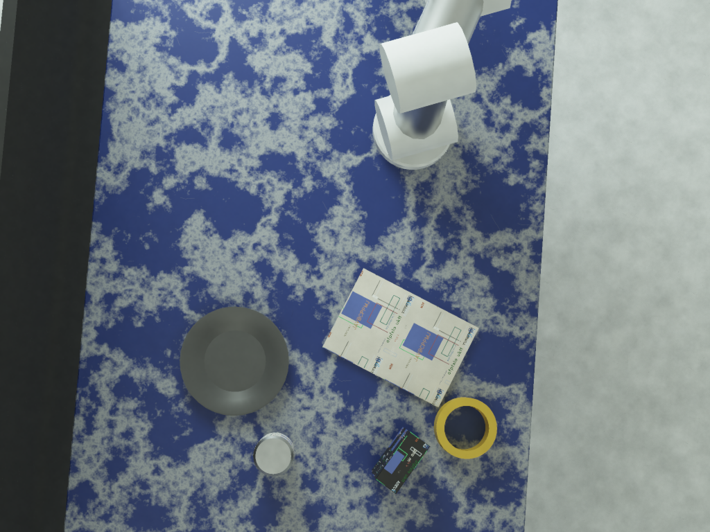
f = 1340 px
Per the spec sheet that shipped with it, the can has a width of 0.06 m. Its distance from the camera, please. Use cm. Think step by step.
True span = 6.0 cm (given)
Edge pixels: (258, 470), (289, 439)
Apparent span = sqrt((289 - 258)**2 + (470 - 439)**2) = 44 px
Distance from the camera = focal length * true span / apparent span = 1340 * 6.0 / 44 = 182.7 cm
